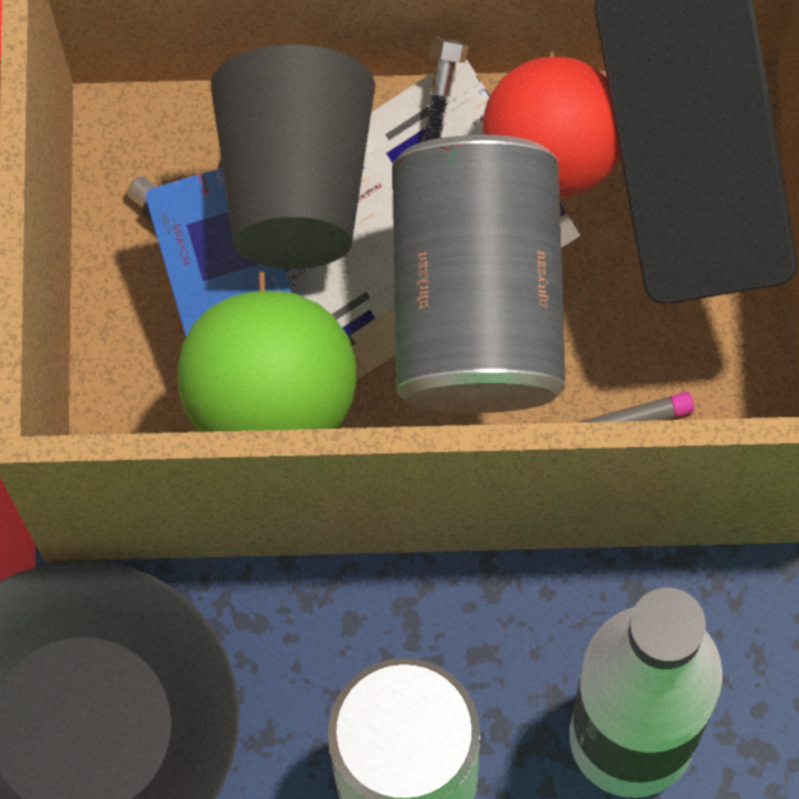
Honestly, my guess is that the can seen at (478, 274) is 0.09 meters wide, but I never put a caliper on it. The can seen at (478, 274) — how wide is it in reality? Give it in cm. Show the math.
Distance from the camera ≈ 128.0 cm
Opposite edges: (395, 275), (561, 272)
Size in pixels = √((561 - 395)² + (275 - 272)²) = 166 px
Focal length ≈ 2940 px
Physical size = distance from the camera × size in pixels / focal length = 128.0 × 166 / 2940 = 7.2 cm
